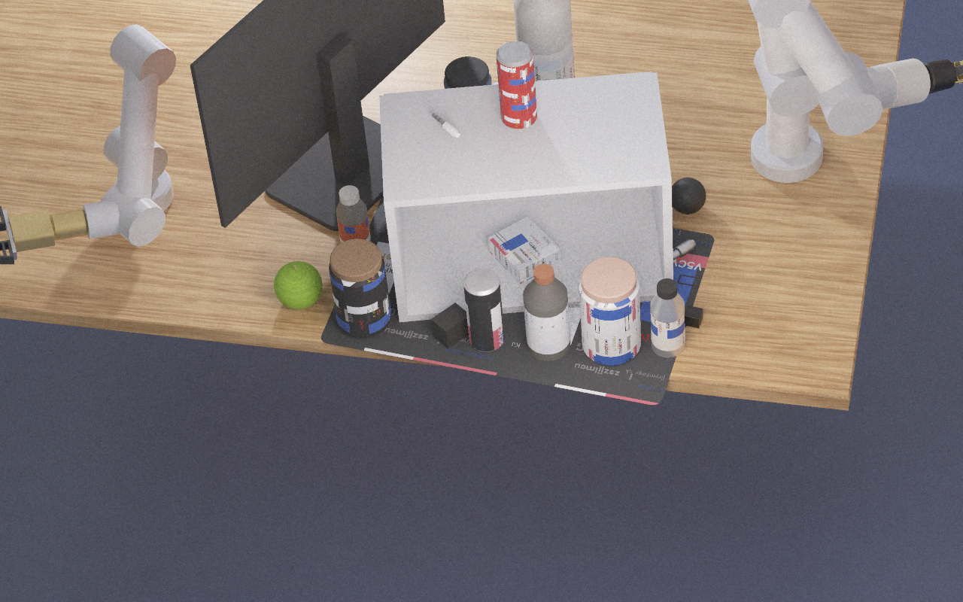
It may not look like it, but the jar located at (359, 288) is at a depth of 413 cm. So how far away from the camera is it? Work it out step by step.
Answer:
Distance from the camera ~ 413.0 cm (your figure)
No estimate is needed, so the answer is 413.0 cm.
